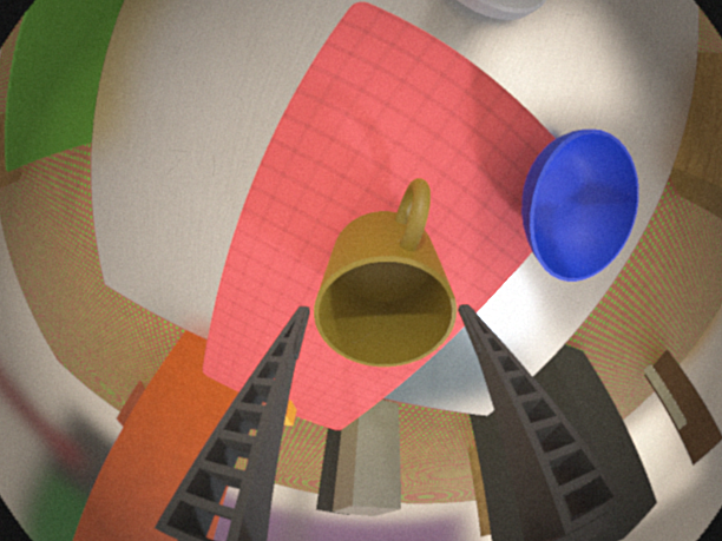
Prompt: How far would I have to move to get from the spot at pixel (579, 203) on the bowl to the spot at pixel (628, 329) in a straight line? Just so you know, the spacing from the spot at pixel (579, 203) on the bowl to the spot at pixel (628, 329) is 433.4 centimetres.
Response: 433.4 centimetres

